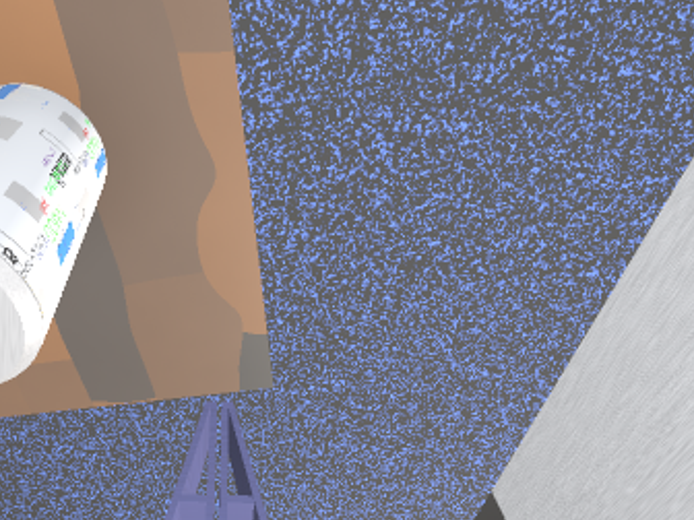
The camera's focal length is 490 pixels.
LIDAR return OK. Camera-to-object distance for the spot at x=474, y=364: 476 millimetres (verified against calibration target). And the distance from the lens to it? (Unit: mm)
476 millimetres from the camera.

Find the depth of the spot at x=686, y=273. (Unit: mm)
The camera is 714 millimetres from the spot at x=686, y=273.

